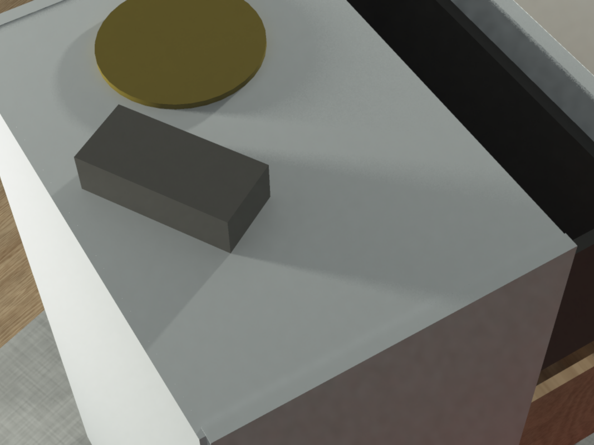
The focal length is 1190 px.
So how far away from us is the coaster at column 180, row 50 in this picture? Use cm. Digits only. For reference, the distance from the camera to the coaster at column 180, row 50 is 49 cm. 49
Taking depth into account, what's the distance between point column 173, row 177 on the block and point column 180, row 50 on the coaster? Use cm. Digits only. 8.2
